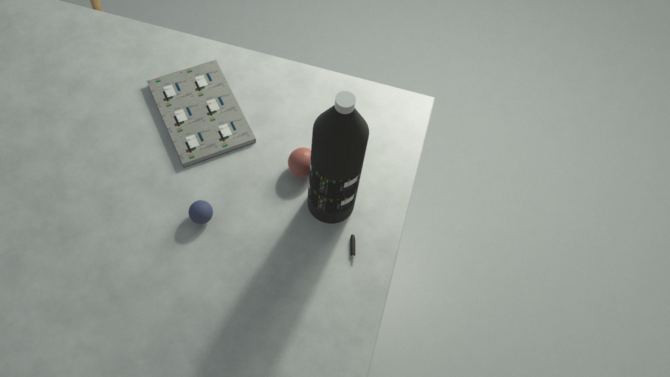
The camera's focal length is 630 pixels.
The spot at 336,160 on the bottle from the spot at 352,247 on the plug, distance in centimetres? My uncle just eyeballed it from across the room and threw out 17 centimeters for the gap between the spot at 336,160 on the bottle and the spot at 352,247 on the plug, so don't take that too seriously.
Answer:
21.7 centimeters
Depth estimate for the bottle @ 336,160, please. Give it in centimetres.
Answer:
97.7 centimeters
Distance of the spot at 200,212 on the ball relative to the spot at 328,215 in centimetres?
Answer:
22.5 centimeters
